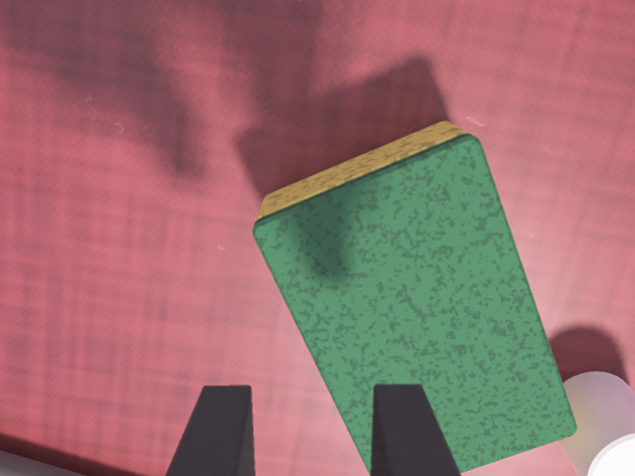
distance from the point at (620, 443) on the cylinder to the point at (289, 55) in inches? Approximately 6 inches.
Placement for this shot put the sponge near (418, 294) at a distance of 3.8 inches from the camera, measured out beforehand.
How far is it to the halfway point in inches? It works out to 1.9 inches.
